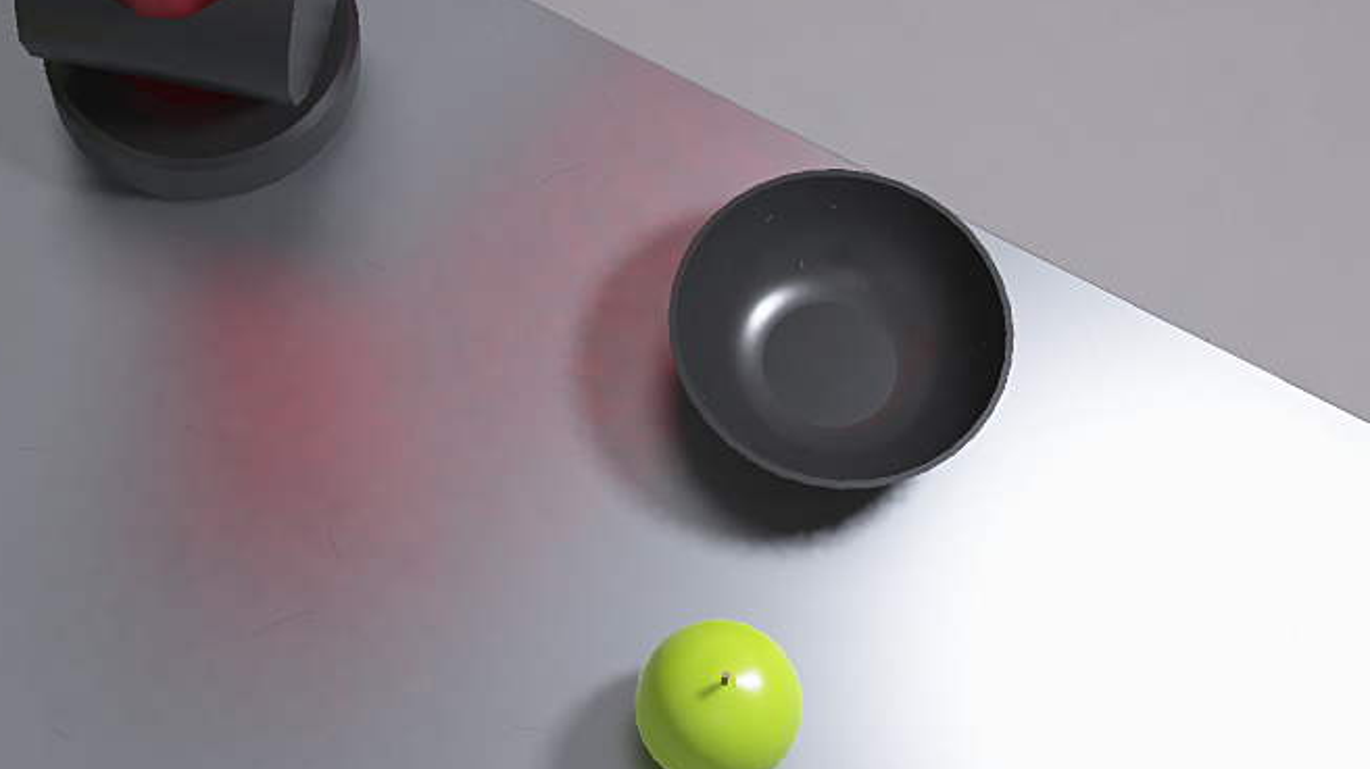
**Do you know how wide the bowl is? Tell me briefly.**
It's about 137 mm across.

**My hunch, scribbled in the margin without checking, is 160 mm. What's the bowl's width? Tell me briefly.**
It measures about 137 mm.

